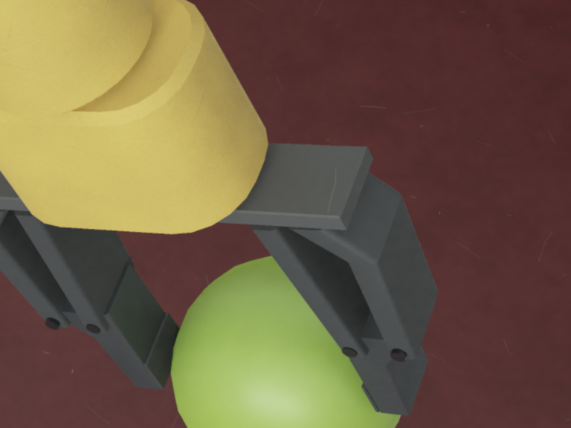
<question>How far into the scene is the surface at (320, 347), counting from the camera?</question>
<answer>60.1 cm</answer>
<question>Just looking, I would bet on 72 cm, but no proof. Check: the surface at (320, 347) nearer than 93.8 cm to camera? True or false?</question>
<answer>True</answer>
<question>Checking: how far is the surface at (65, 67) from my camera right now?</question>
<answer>49 cm</answer>
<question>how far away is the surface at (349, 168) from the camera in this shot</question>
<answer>52.9 cm</answer>
